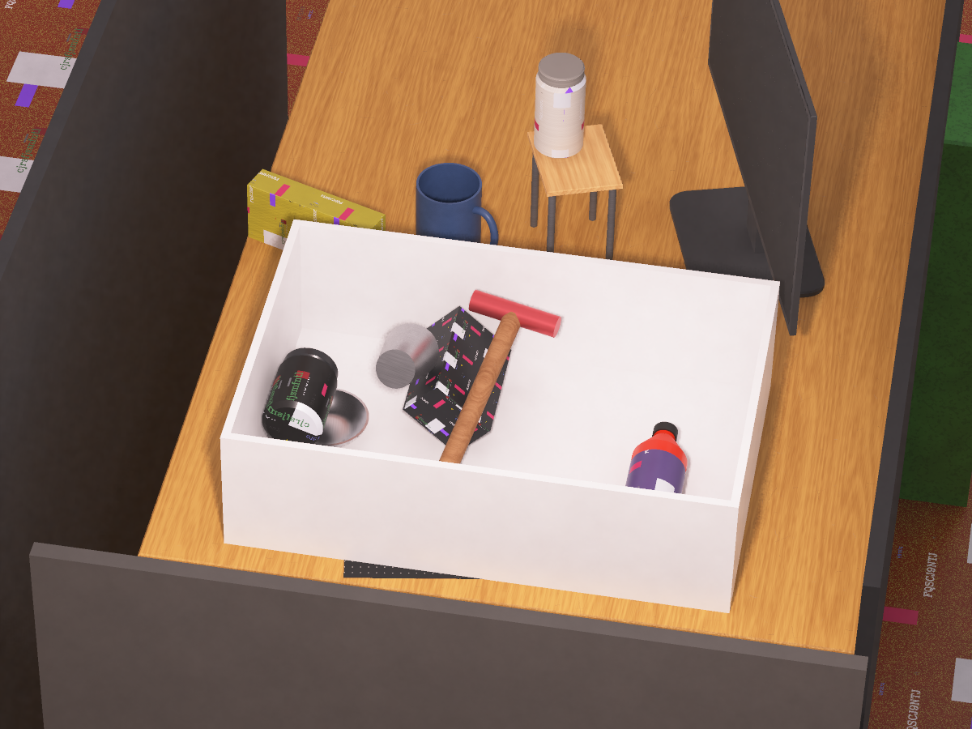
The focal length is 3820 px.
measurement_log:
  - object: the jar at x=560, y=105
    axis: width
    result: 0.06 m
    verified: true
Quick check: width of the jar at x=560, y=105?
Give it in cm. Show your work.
True size = 6.0 cm (your figure)
There's nothing to calculate: the width is 6.0 cm.
